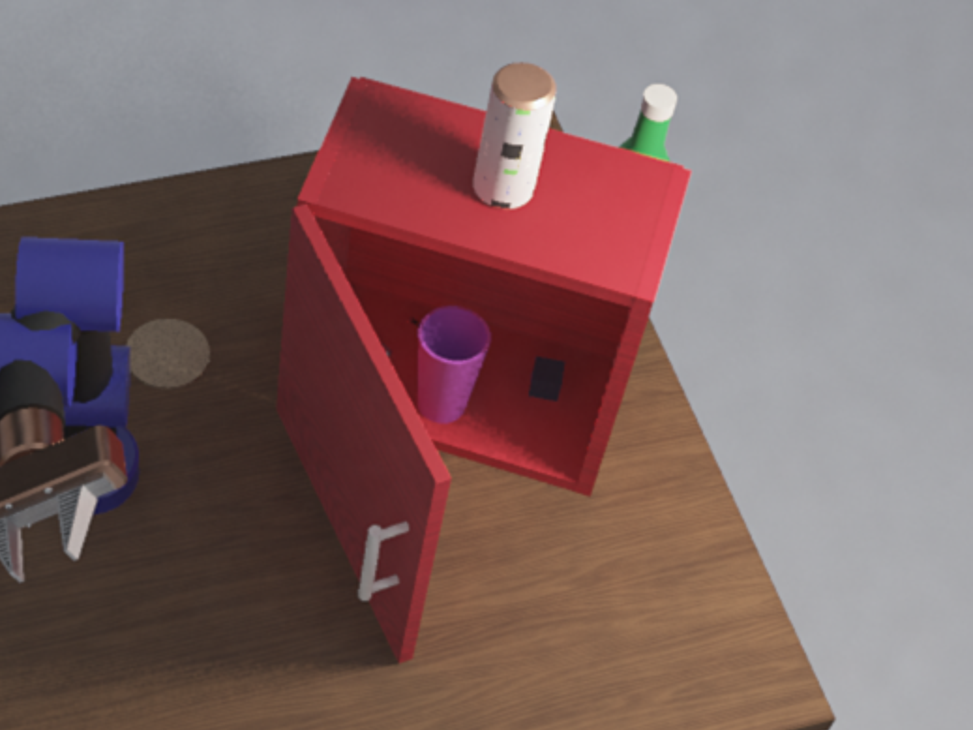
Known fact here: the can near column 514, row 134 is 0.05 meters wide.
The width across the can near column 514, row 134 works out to 0.05 meters.
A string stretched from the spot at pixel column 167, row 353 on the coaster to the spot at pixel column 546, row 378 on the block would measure 0.39 meters.
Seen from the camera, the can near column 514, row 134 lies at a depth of 1.72 meters.
